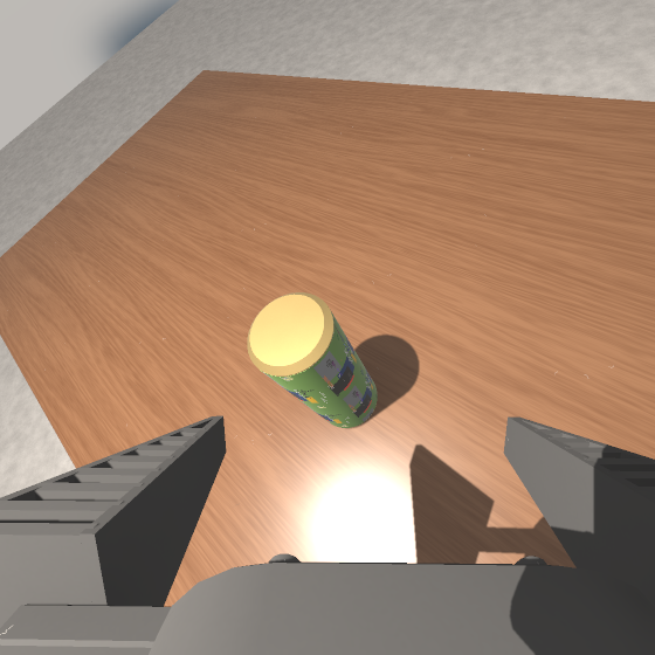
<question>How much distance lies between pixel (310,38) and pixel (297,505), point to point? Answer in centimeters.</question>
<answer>279.4</answer>
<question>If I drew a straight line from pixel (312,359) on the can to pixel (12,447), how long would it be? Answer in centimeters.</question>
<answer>172.5</answer>
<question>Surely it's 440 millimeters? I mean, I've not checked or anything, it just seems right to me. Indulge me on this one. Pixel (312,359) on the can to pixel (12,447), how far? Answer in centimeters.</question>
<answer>172.5</answer>
